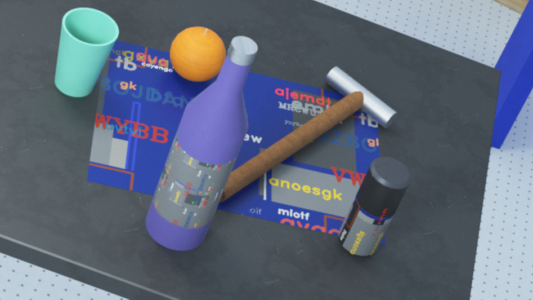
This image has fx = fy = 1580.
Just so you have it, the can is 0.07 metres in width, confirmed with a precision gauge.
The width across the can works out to 0.07 metres.
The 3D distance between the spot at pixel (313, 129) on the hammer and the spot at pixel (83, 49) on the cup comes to 0.45 metres.
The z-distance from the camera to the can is 2.61 metres.
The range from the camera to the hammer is 2.85 metres.
